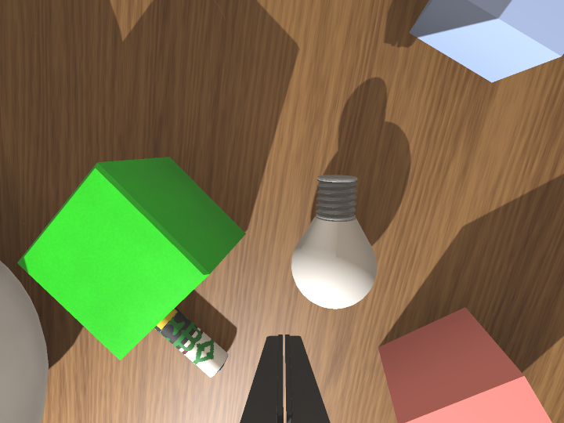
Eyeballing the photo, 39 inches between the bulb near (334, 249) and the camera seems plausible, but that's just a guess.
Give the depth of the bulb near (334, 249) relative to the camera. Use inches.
about 4.8 inches

